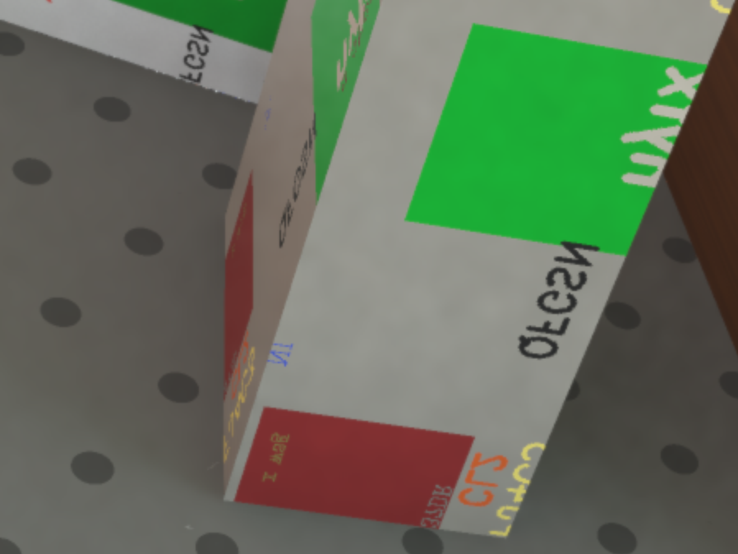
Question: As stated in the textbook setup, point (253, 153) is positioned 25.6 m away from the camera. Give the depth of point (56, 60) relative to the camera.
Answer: around 28 inches

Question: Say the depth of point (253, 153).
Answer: It looks closer to 25.6 inches, so I'd double-check that 25.6 m.

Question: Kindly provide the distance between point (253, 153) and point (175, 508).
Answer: around 3.6 inches

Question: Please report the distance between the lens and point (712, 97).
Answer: around 28 inches

